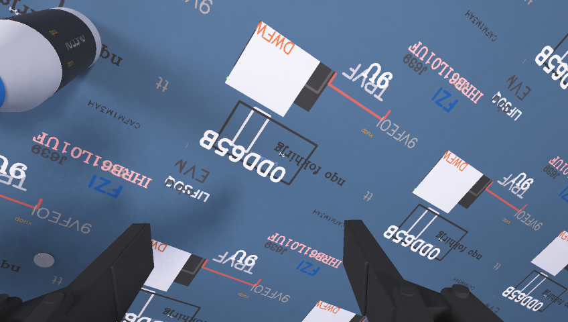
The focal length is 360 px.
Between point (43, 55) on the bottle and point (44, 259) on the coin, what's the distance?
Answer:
Roughly 25.6 cm in a straight line.
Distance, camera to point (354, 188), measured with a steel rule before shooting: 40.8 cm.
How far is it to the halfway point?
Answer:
Going by the figure you gave, it's 20.4 cm.
